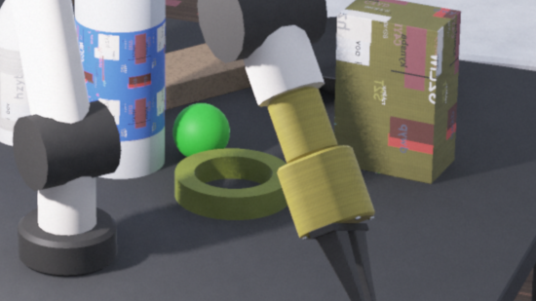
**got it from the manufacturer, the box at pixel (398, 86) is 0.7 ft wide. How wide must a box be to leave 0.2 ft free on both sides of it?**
1.1 ft.

